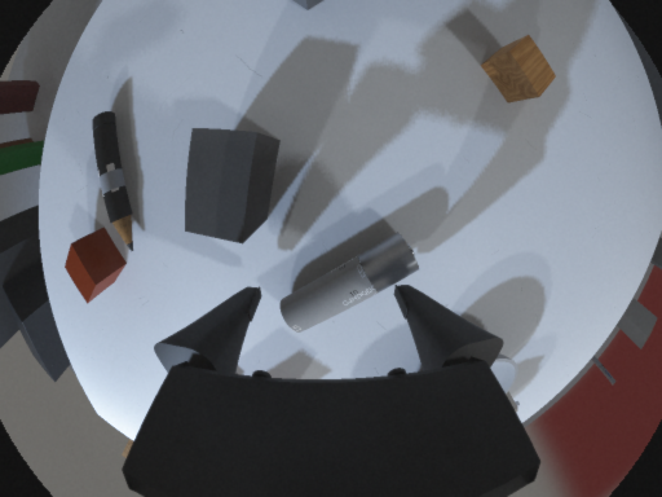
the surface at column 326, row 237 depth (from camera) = 5in
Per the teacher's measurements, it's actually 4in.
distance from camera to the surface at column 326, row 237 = 4in
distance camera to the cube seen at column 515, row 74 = 2in
